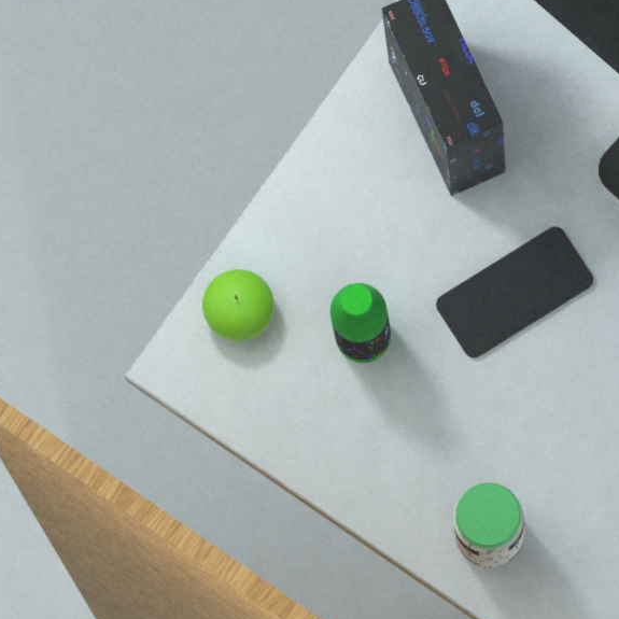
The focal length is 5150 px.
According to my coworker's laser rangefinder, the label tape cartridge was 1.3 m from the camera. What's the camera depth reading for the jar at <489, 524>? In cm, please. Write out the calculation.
Physical span ≈ 6.8 cm
Opposite edges: (453, 524), (523, 524)
Span in pixels = 523 - 453 = 70 px
Depth = focal length × physical span / span in pixels = 5150 × 6.8 / 70 = 500.3 cm
